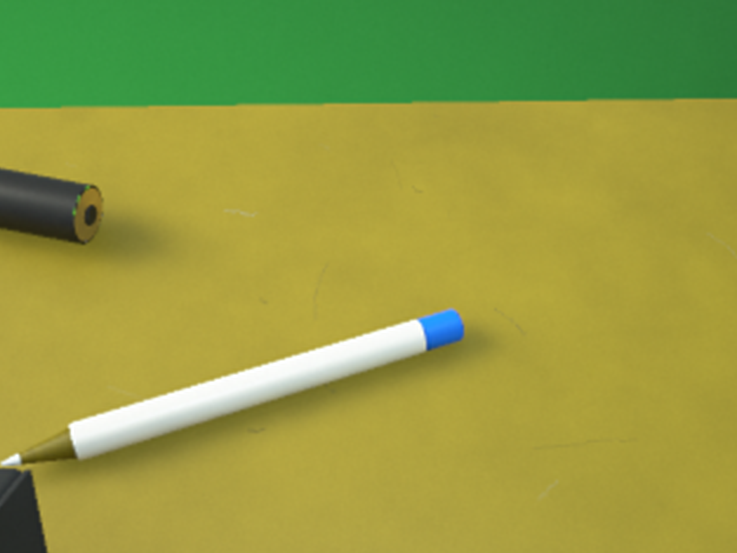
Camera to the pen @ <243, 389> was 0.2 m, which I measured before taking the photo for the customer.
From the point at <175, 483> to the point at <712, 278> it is 0.16 m.
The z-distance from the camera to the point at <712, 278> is 0.24 m.
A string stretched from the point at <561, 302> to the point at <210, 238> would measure 0.1 m.
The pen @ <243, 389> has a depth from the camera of 0.2 m.
